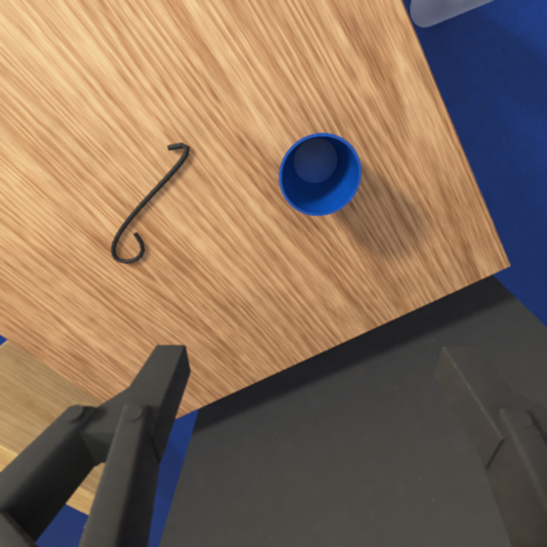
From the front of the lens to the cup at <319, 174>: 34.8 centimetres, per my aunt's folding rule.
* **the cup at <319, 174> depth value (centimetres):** 34.8
